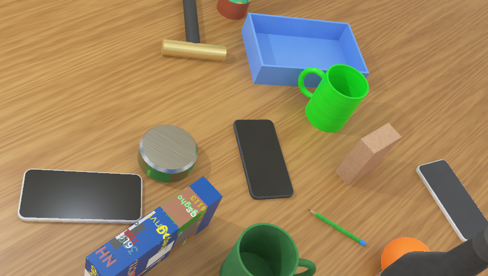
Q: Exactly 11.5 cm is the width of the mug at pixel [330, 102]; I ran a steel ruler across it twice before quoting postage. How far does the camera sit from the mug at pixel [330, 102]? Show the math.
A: Actual span = 11.5 cm (given)
Edges: (301, 72), (354, 111)
Apparent span = sqrt((354 - 301)^2 + (111 - 72)^2) = 66 px
Focal length ≈ 510 px
Distance from the camera = focal length * actual span / apparent span = 510 * 11.5 / 66 = 88.9 cm
